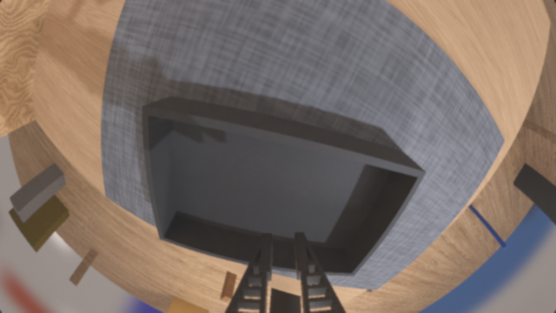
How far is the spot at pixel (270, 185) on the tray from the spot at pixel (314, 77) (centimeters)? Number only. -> 11.2
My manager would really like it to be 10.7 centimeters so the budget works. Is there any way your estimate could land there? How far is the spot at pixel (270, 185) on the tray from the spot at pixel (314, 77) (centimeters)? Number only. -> 11.2
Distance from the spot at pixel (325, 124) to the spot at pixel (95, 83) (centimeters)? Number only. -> 27.9
